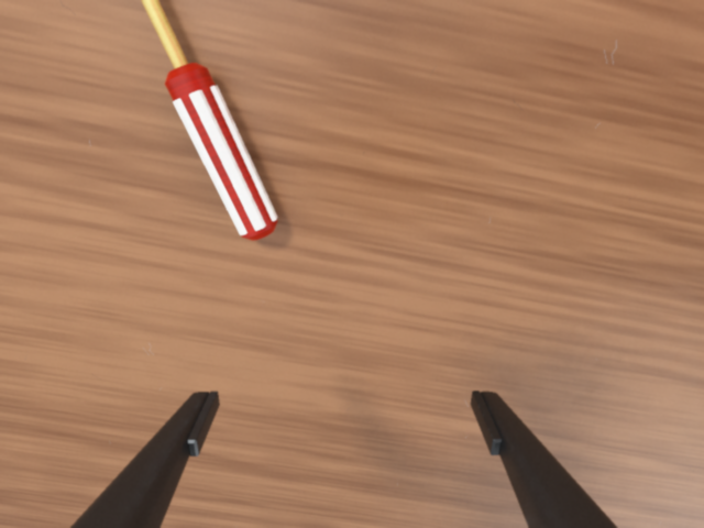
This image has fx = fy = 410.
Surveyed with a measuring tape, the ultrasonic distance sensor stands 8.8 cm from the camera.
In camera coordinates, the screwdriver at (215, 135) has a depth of 16 cm.
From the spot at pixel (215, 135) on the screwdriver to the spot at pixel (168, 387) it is 15 cm.
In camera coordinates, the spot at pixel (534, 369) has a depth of 23 cm.
